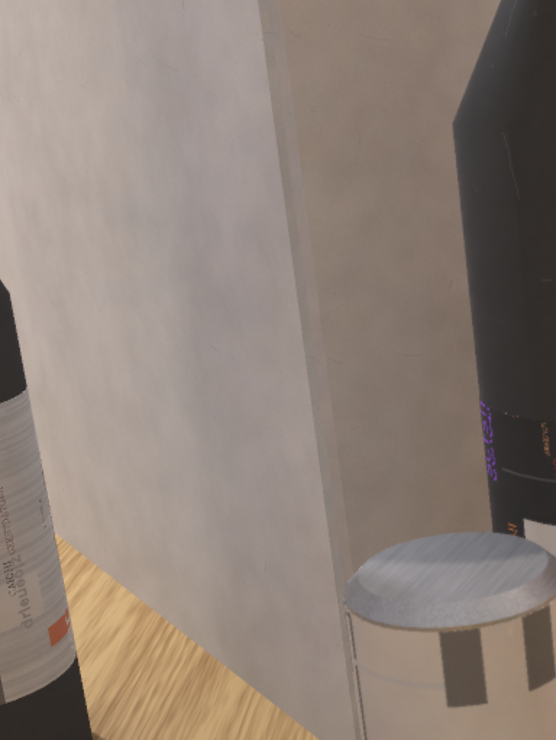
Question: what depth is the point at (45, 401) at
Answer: 77.2 centimetres.

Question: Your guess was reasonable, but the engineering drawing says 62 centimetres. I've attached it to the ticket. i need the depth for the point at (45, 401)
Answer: 62 centimetres.

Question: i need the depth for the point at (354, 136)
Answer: 35 centimetres.

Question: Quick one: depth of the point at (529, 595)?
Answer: 22.8 centimetres.

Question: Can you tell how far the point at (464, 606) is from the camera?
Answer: 22.6 centimetres.

